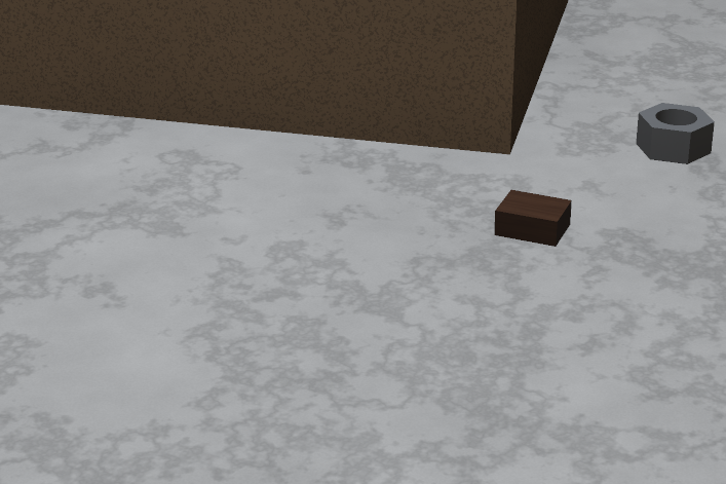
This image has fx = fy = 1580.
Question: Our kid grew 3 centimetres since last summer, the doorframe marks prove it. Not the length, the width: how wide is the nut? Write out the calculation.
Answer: Distance ≈ 76.6 cm
Endpoints: (637, 129), (712, 137)
Span in pixels = √((712 − 637)² + (137 − 129)²) = 75 px
Real span = distance × span in pixels ÷ focal length = 76.6 × 75 ÷ 1580 = 3.6 cm
